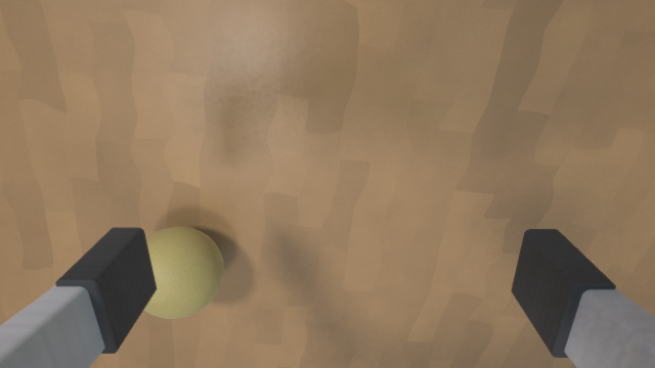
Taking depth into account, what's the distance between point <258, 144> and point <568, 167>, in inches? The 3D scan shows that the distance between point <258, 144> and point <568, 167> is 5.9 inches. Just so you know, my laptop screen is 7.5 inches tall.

5.9 inches

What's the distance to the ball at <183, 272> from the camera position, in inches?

~6.6 inches

